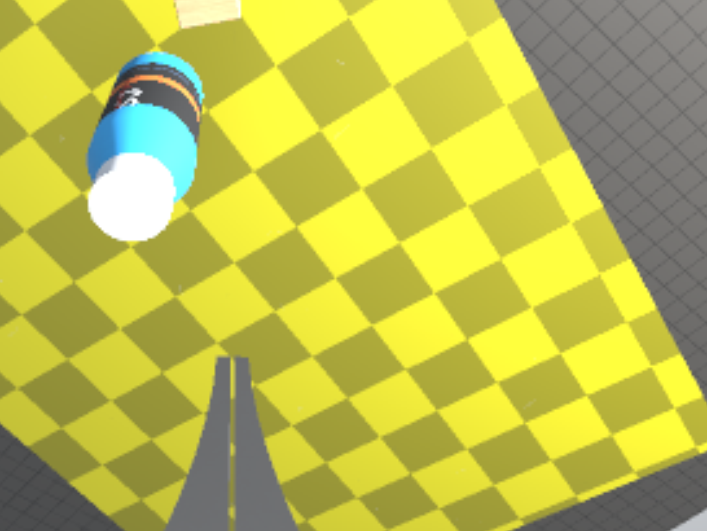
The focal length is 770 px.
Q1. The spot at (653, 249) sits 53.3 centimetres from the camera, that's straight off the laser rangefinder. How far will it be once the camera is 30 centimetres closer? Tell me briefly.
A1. That comes to 23.3 centimetres.

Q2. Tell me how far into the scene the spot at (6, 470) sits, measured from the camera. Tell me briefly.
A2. The depth of the spot at (6, 470) is 57.9 centimetres.

